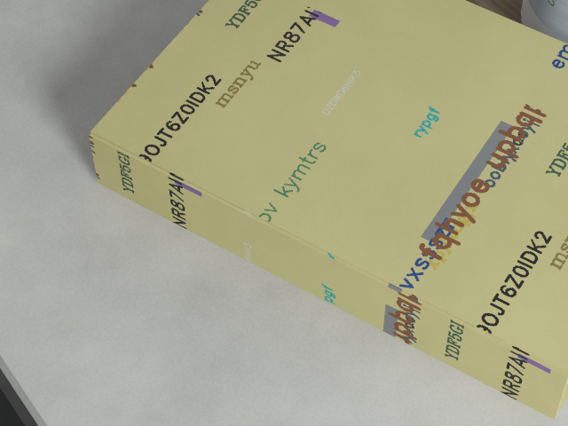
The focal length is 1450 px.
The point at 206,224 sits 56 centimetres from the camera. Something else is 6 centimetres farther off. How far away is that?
62 centimetres
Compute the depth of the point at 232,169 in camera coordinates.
54.9 centimetres
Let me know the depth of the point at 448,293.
51.6 centimetres
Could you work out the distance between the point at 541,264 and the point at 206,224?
12.9 centimetres
